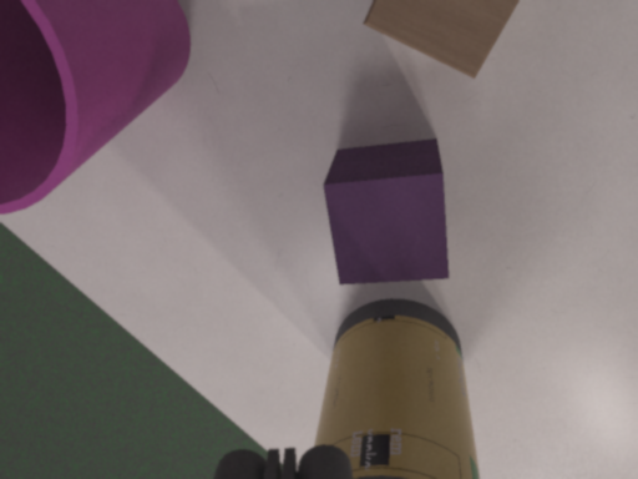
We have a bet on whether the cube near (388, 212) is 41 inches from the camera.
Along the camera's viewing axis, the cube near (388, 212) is 8 inches out.
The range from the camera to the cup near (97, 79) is 5 inches.
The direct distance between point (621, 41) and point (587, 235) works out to 3 inches.
